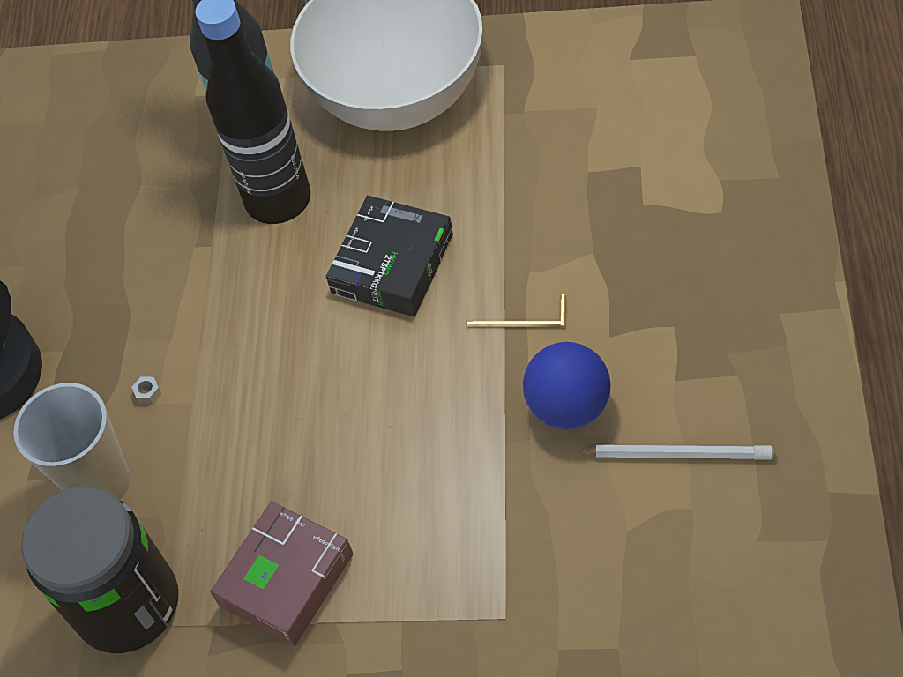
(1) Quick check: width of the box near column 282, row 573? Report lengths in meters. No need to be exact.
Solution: About 0.07m.
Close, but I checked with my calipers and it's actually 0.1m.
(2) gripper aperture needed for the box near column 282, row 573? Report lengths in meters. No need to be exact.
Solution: That's given as 0.1m.
